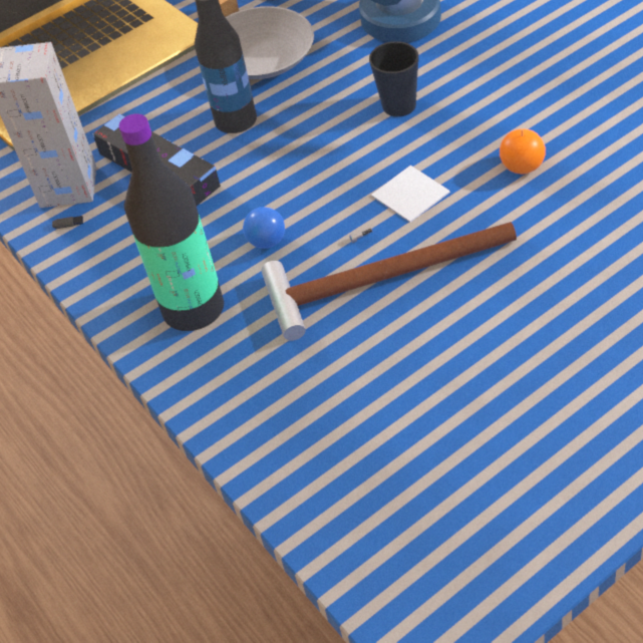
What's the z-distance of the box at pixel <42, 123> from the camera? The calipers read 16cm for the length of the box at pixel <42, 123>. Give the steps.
Actual span = 16.0 cm (as stated)
Edge pixels: (12, 46), (71, 204)
Apparent span = √((71 - 12)² + (204 - 46)²) = 169 px
Focal length ≈ 1240 px
Distance from the camera = focal length × actual span / apparent span = 1240 × 16.0 / 169 = 117.4 cm
